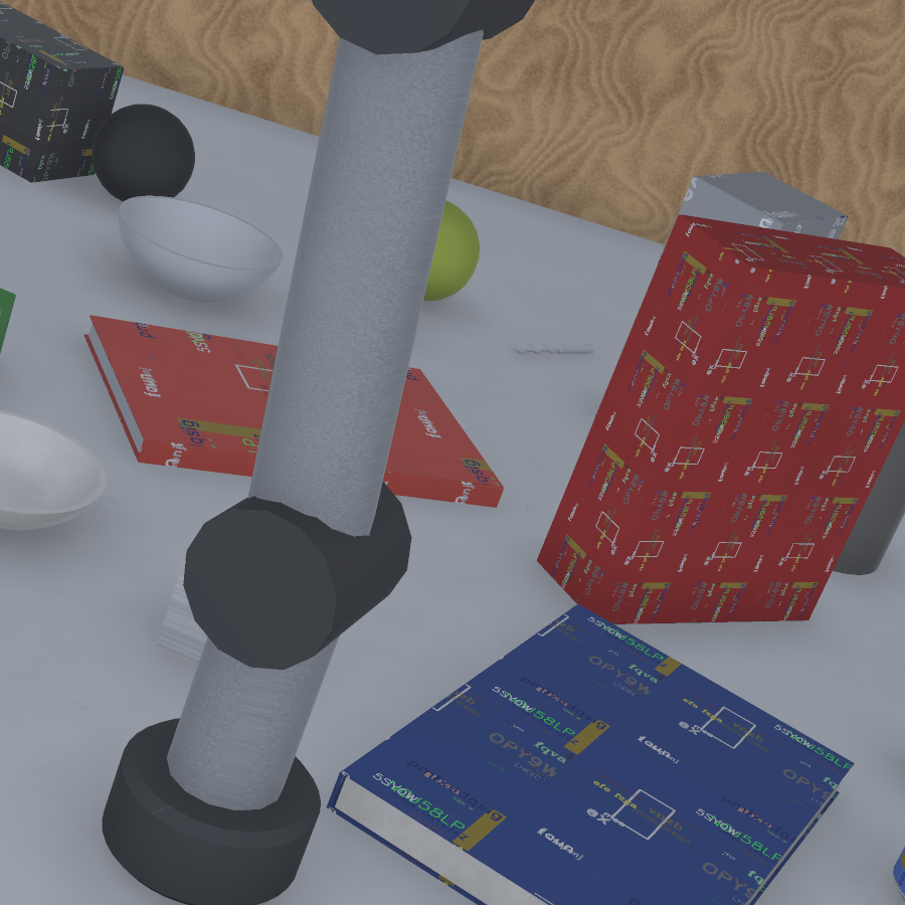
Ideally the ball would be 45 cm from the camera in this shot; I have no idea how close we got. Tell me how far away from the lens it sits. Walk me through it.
True size ≈ 6.5 cm
Opposite edges: (91, 155), (193, 147)
Size in pixels = √((193 − 91)² + (155 − 147)²) = 102 px
Focal length ≈ 1910 px
Depth = focal length × true size / size in pixels = 1910 × 6.5 / 102 = 121.7 cm
